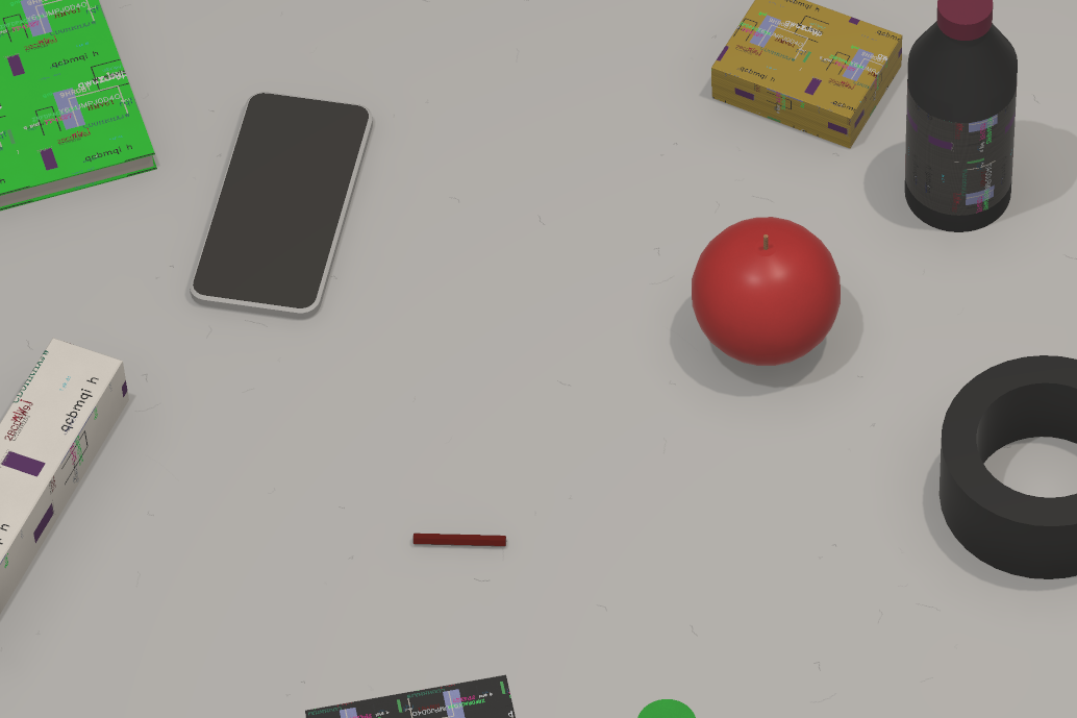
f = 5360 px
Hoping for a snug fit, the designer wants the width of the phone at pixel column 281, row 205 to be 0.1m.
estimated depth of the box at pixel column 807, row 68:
3.03m
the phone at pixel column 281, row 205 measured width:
0.07m
